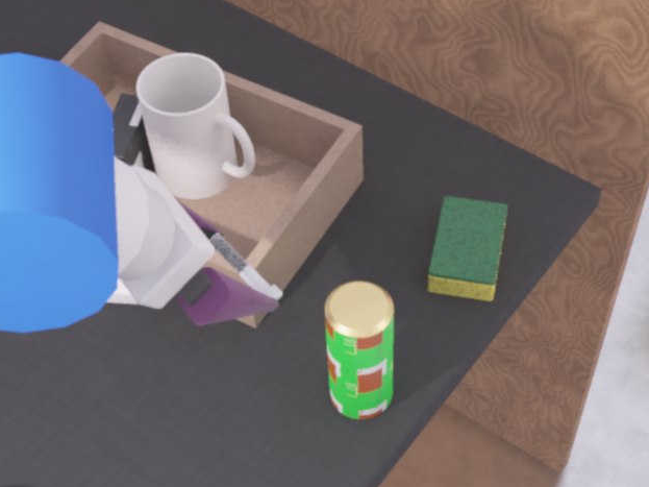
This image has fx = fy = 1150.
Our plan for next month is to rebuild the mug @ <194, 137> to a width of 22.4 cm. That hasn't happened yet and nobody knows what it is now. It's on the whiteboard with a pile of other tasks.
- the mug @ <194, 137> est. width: 8 cm
